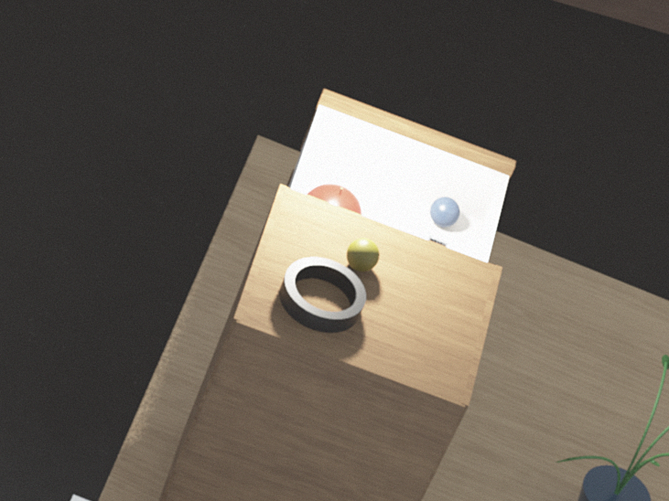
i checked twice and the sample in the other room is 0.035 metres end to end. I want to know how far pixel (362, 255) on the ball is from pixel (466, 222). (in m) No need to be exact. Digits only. 0.4
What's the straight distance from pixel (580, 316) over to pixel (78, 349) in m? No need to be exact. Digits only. 1.2
